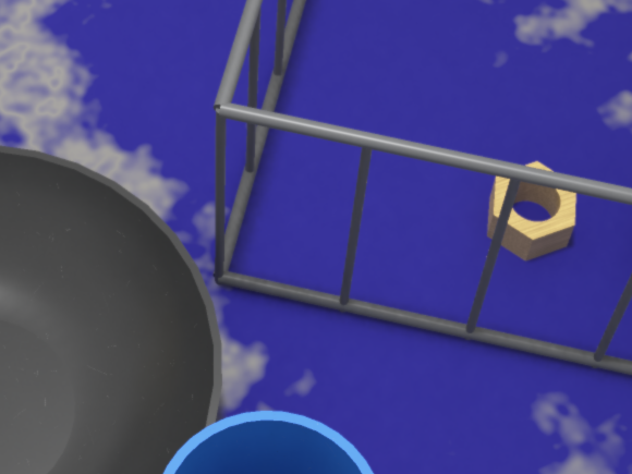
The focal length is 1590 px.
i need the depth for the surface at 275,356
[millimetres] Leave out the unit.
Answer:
607
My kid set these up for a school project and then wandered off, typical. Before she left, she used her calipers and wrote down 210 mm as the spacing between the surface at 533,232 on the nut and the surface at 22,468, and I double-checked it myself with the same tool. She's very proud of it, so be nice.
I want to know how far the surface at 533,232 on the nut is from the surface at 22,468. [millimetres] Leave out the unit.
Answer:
210
